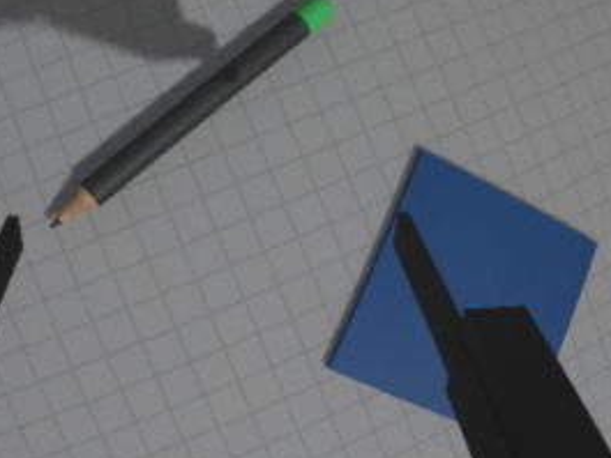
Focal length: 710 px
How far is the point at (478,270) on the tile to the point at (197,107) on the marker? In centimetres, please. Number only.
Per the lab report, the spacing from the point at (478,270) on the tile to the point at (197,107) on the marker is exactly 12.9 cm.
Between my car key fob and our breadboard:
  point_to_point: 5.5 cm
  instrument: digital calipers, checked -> 12.9
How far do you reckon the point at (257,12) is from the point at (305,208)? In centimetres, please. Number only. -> 7.9
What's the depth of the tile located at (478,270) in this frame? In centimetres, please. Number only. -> 28.4
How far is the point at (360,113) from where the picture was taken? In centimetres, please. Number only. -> 28
